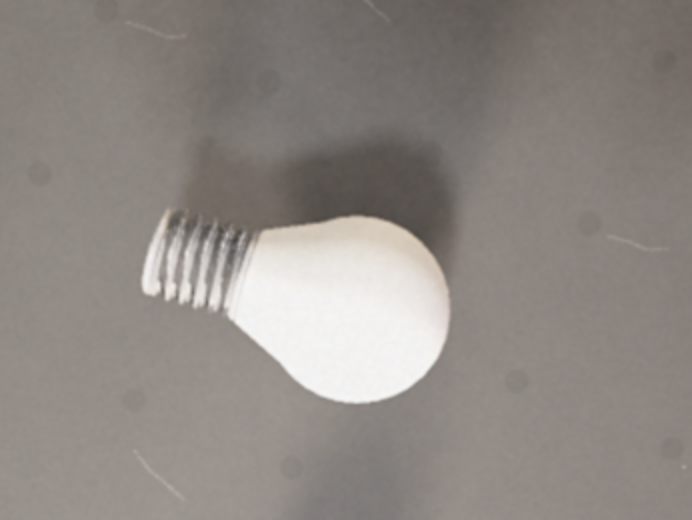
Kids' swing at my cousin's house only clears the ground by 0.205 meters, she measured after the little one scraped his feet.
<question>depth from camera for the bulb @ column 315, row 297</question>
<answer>~0.193 meters</answer>
